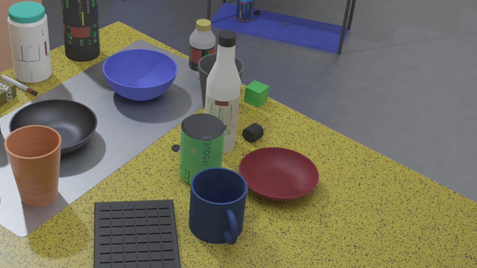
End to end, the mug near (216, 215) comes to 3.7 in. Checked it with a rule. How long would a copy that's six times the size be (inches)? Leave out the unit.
22.2

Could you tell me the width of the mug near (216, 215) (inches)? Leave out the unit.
2.6

